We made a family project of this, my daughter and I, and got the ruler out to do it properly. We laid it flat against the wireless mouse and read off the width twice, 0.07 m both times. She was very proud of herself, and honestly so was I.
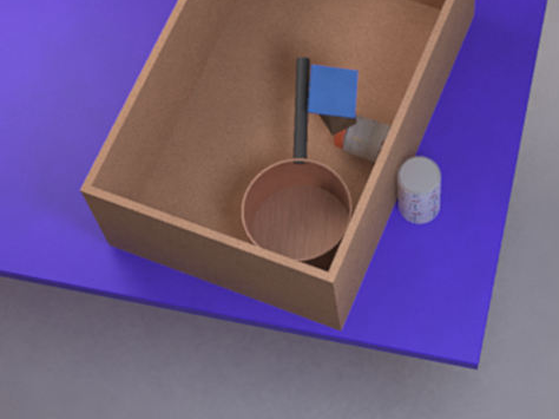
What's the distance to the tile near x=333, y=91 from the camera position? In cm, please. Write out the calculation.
Physical size ≈ 7.6 cm
Edge pixels: (309, 89), (356, 93)
Apparent size = √((356 − 309)² + (93 − 89)²) = 47 px
Focal length ≈ 1500 px
Distance = focal length × physical size ÷ apparent size = 1500 × 7.6 ÷ 47 = 242.6 cm
